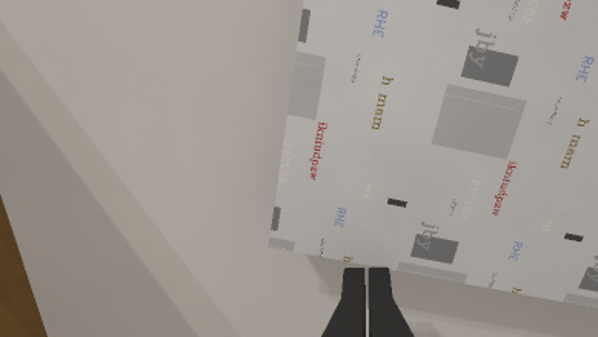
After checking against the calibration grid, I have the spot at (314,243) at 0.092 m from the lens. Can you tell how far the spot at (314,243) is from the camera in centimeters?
9.2 centimetres

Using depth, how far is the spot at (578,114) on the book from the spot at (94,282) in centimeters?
13.1 centimetres

